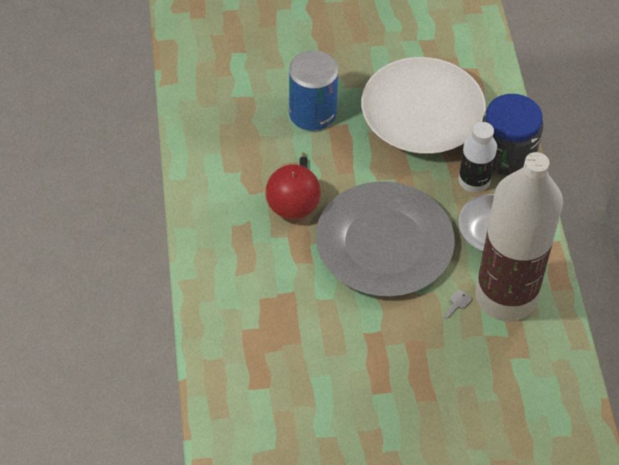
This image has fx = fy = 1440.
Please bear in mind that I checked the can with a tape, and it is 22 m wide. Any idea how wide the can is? About 0.07 m, going by the photo. Is 22 m a typo?
